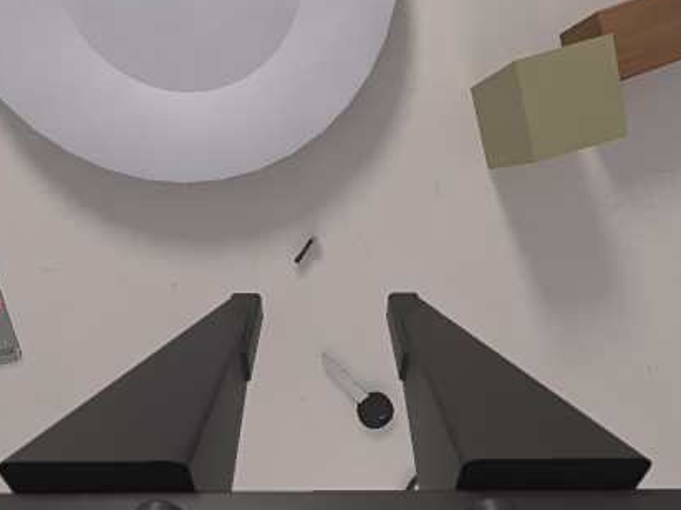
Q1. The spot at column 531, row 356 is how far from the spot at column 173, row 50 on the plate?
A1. 0.231 m

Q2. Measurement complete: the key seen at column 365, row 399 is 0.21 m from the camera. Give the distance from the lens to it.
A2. 0.21 m

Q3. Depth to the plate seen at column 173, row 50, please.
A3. 0.175 m

